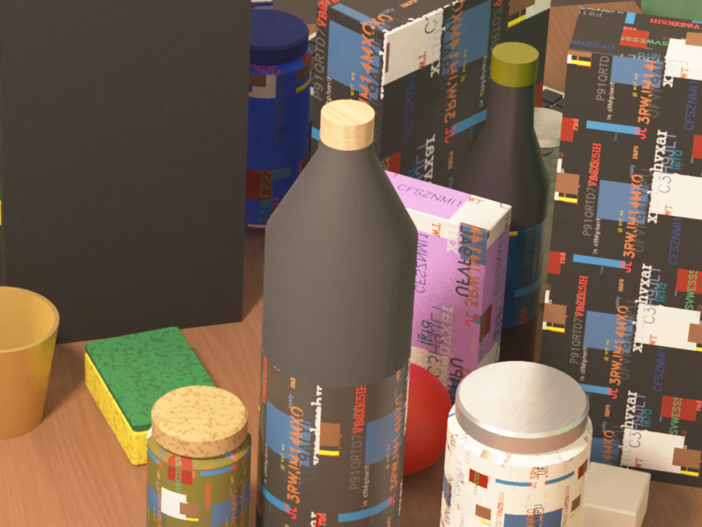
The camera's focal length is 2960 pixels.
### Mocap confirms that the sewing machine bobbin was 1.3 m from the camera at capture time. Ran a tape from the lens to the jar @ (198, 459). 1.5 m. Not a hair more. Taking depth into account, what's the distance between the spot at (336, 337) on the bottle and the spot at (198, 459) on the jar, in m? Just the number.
0.1

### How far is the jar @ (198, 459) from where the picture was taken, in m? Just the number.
1.5

